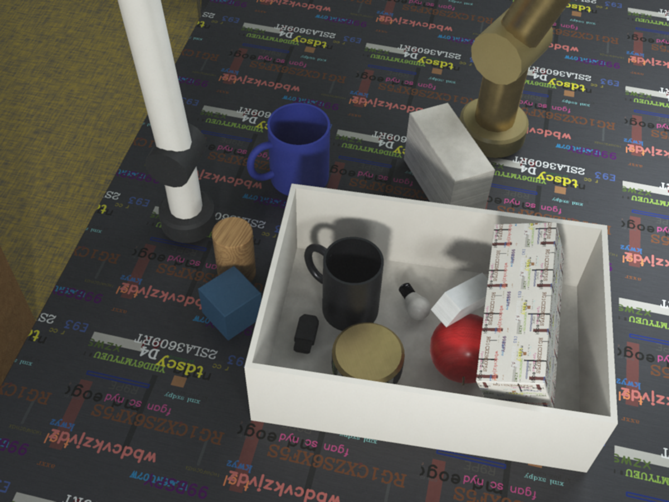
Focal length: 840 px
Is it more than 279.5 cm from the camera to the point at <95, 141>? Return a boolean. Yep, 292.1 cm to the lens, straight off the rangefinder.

True

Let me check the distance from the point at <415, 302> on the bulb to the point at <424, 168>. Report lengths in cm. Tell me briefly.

Straight line: 25.2 cm.

